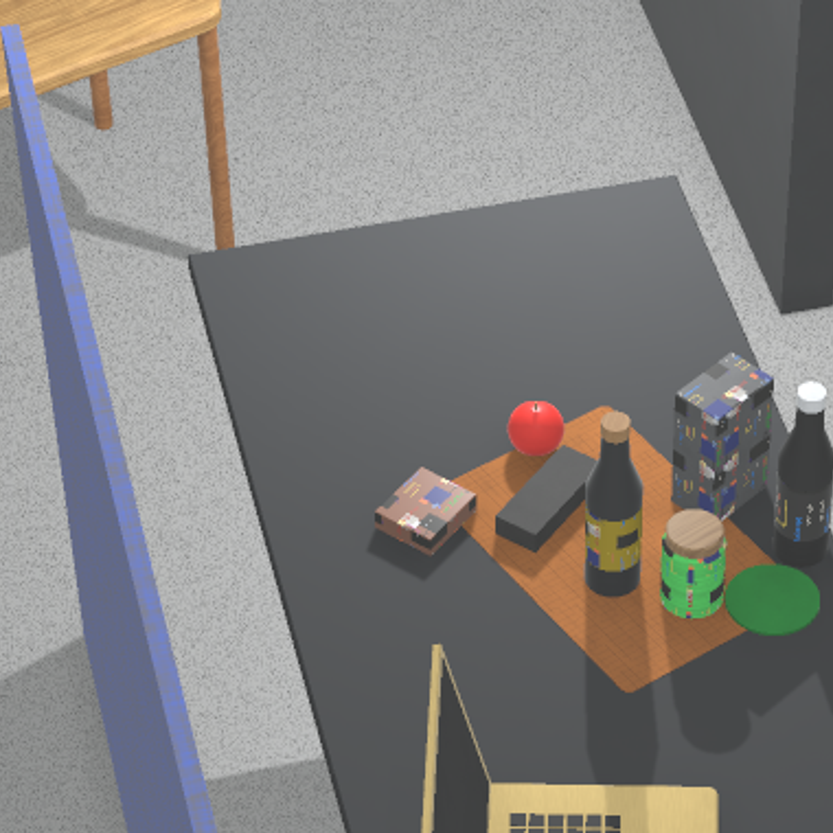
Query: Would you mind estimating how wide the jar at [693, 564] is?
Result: ~6 cm
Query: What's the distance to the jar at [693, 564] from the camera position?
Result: ~366 cm
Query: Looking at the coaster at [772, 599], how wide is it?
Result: ~10 cm
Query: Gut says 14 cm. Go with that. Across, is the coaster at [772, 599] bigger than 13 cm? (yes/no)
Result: no
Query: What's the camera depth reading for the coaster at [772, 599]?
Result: ~374 cm
